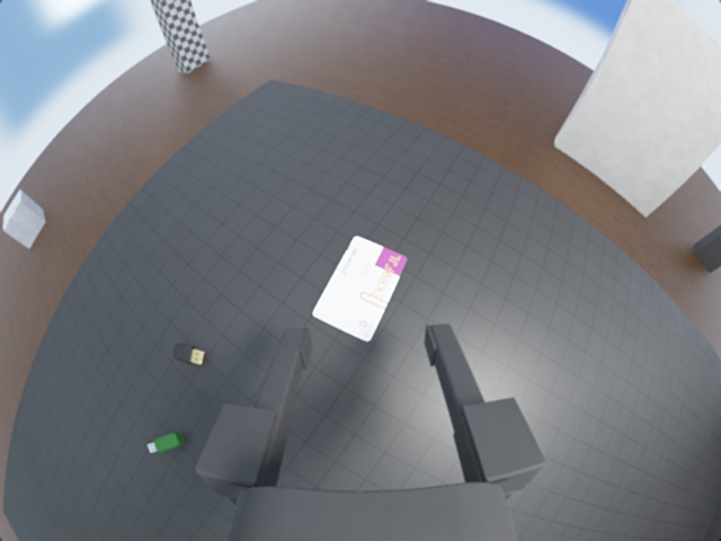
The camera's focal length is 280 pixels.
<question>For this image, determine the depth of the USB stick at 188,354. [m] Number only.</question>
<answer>0.209</answer>
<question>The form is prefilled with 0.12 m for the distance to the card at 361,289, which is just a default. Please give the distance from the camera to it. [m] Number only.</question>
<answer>0.245</answer>
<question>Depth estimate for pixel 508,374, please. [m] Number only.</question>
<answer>0.213</answer>
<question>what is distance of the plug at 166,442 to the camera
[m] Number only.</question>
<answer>0.173</answer>
